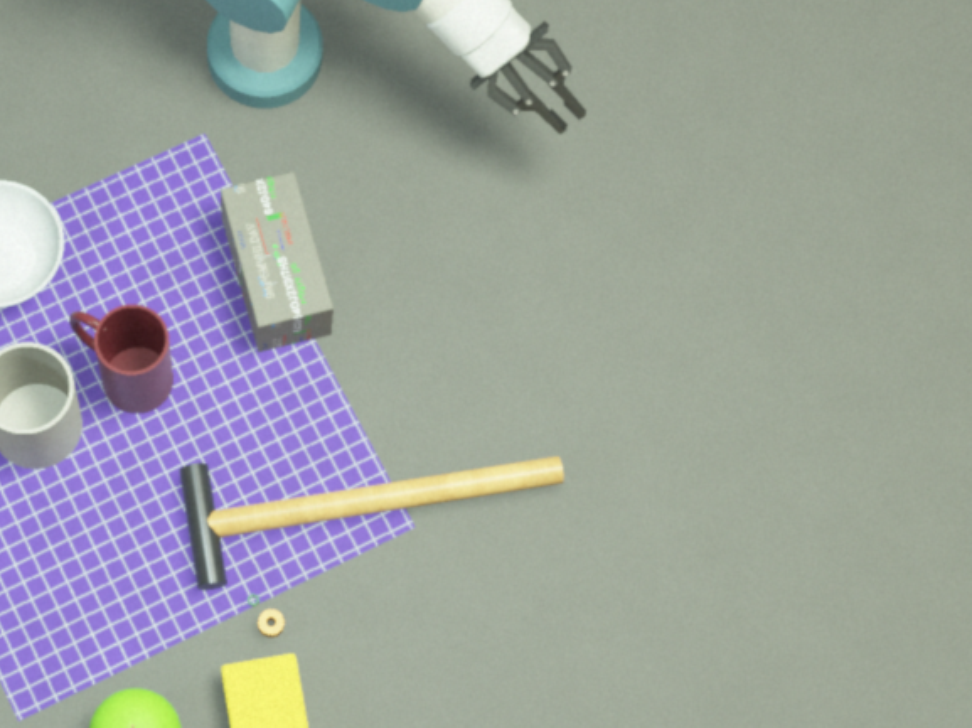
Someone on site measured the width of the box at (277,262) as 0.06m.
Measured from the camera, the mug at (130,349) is 1.75m away.
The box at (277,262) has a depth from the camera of 1.72m.
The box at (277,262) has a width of 0.06m.
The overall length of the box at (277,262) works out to 0.12m.
